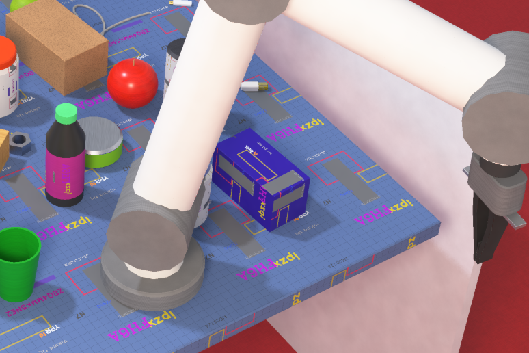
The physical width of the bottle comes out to 0.05m.
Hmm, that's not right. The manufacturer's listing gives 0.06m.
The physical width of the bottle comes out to 0.06m.
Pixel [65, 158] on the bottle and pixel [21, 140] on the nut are 0.19m apart.
